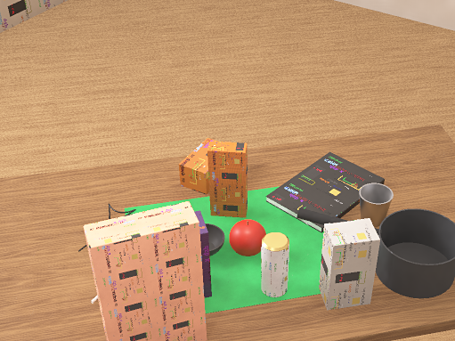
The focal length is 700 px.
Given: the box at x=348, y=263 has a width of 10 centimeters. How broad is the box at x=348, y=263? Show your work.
Actual size = 10.0 cm, as given
So the width is 10.0 cm.
